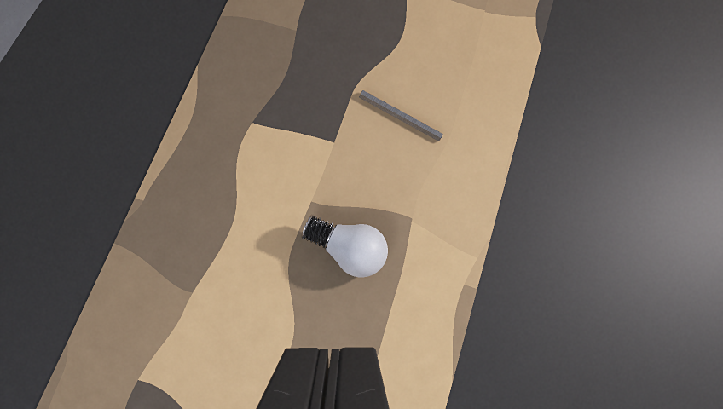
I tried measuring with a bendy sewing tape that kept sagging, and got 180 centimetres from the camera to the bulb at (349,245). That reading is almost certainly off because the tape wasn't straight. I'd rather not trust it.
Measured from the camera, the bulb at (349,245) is 29.7 centimetres away.
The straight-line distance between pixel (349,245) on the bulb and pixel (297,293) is 5.1 centimetres.
